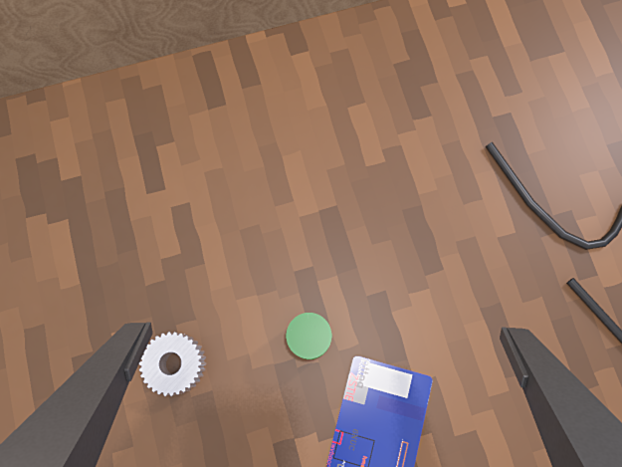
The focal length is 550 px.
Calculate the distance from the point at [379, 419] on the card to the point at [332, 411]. Roughly 3 centimeters
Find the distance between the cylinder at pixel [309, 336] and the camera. Roughly 34 centimeters
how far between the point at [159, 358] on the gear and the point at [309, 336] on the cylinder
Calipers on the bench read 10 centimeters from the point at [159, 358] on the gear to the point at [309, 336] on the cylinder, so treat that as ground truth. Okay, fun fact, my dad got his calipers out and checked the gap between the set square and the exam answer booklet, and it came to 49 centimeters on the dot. 10 centimeters
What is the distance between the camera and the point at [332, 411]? Roughly 37 centimeters
